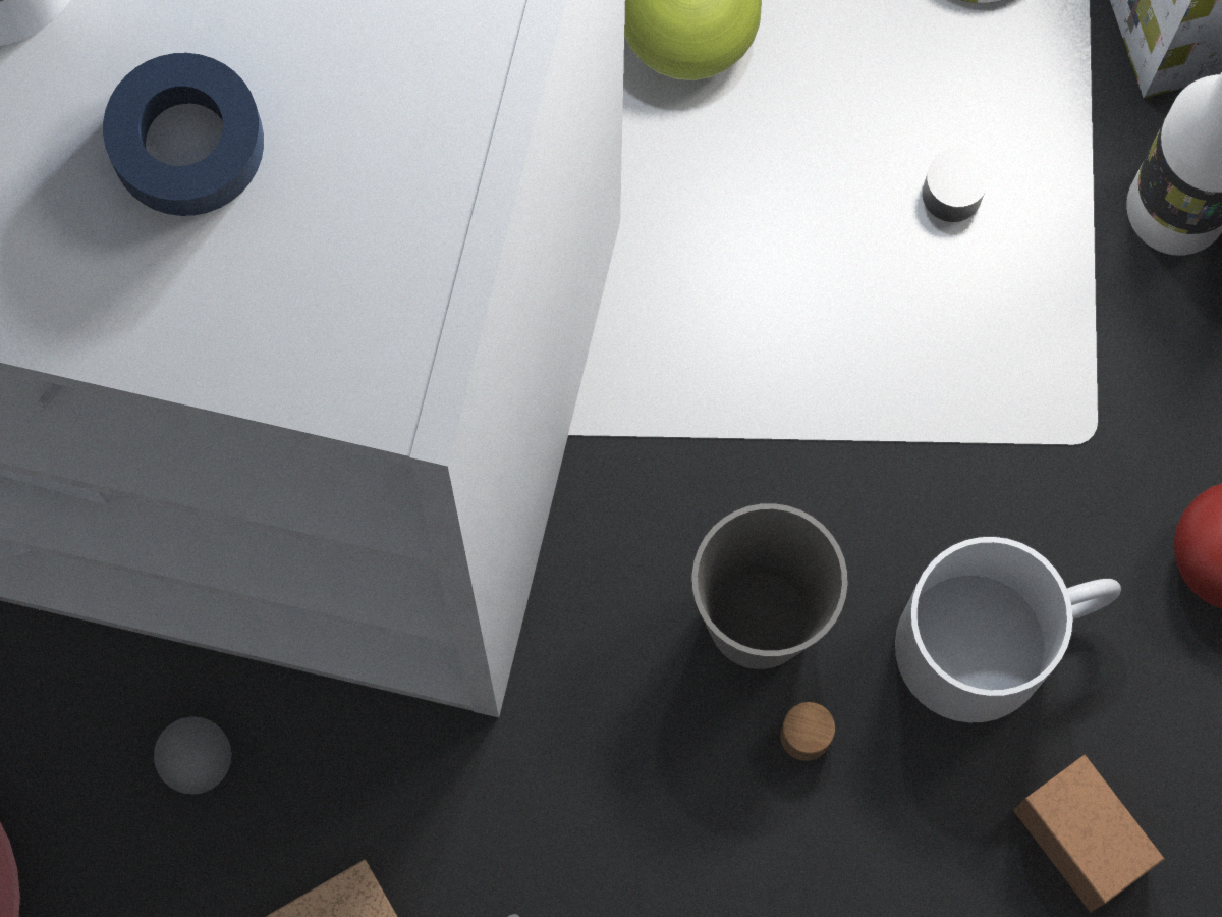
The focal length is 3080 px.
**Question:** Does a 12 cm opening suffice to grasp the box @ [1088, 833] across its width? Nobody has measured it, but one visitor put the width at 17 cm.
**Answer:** yes

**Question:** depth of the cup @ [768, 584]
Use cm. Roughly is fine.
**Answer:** 176 cm

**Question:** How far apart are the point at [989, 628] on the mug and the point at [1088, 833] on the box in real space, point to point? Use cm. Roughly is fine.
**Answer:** 14 cm

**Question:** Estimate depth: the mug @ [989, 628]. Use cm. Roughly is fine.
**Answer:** 175 cm

